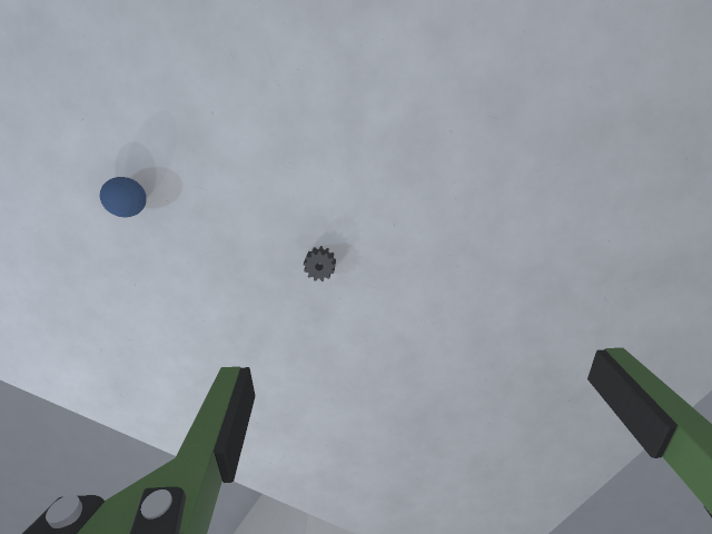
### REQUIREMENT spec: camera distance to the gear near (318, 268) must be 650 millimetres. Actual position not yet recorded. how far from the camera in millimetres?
412 millimetres

